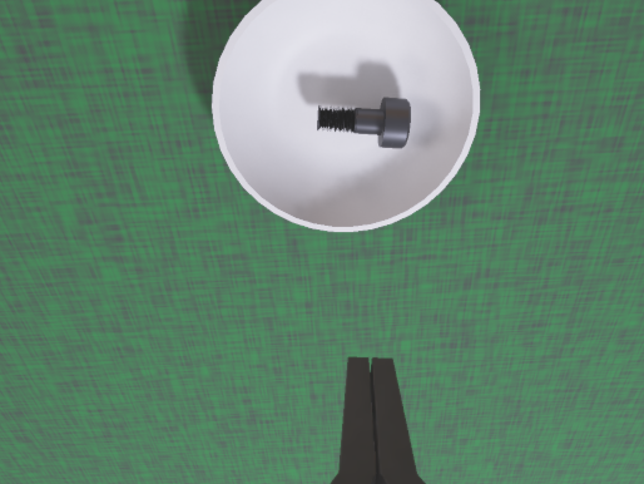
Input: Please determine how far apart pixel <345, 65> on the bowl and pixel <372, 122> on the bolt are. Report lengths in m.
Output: ~0.029 metres
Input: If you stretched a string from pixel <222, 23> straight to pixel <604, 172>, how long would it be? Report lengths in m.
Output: ~0.209 metres
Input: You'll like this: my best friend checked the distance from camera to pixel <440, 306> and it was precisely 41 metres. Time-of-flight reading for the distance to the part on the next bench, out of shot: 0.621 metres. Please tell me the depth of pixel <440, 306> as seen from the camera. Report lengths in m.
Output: About 0.302 metres, going by the photo. Is 41 metres a typo?
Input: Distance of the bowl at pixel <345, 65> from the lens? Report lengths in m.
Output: ~0.213 metres
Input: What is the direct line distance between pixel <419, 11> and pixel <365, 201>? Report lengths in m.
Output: ~0.092 metres
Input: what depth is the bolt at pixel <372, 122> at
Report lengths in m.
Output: ~0.21 metres
